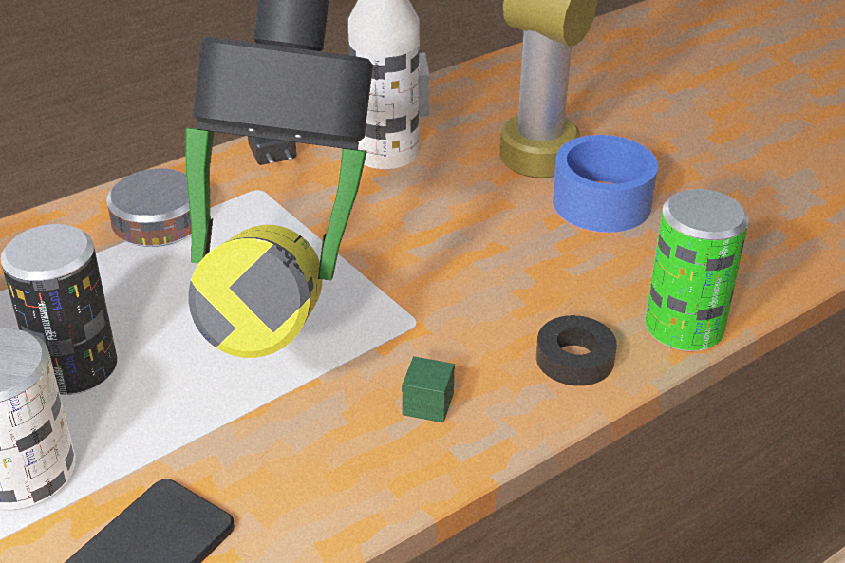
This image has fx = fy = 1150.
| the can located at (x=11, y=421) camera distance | 75.3 centimetres. |
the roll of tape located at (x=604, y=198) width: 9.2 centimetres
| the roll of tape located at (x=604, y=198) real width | 9.2 centimetres. |
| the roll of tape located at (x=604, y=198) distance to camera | 105.5 centimetres. |
